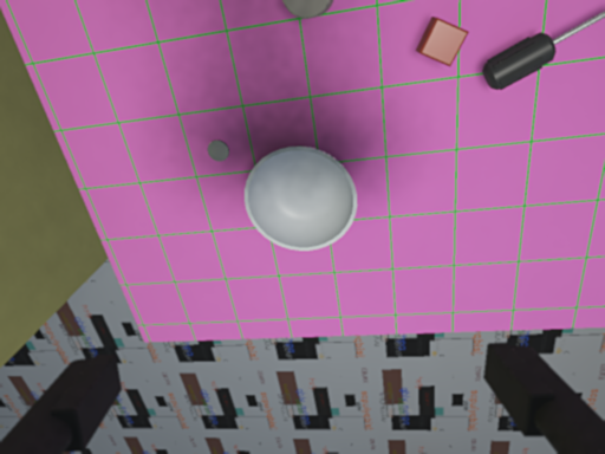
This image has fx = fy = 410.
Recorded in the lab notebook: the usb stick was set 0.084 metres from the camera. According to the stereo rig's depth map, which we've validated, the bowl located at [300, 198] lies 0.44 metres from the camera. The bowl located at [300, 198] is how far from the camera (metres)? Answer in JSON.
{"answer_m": 0.44}
